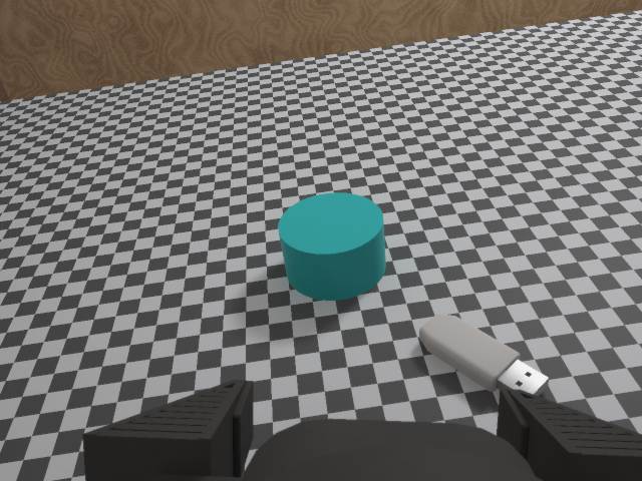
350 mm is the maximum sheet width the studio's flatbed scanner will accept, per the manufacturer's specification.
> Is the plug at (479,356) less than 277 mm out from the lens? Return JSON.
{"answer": true}
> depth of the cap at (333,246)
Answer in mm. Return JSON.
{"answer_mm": 226}
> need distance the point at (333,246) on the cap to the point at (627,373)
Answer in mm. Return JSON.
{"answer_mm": 112}
